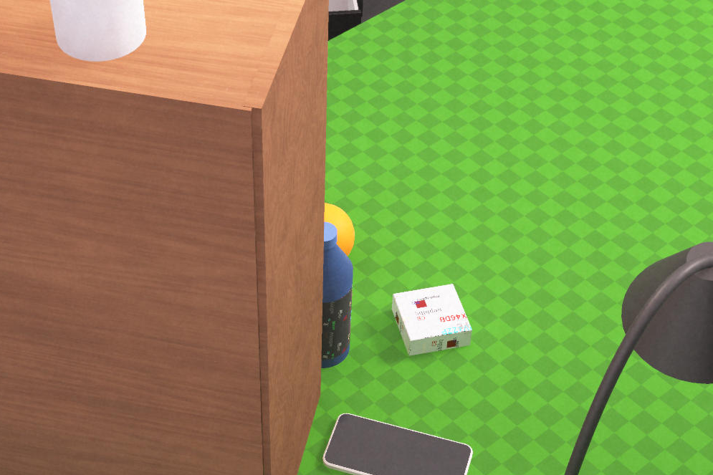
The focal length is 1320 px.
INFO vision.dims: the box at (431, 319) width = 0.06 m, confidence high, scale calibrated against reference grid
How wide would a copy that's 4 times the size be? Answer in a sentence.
It works out to 0.24 m.
